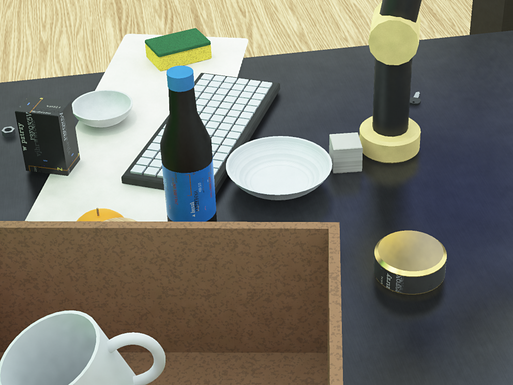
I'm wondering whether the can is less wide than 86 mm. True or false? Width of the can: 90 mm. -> False.
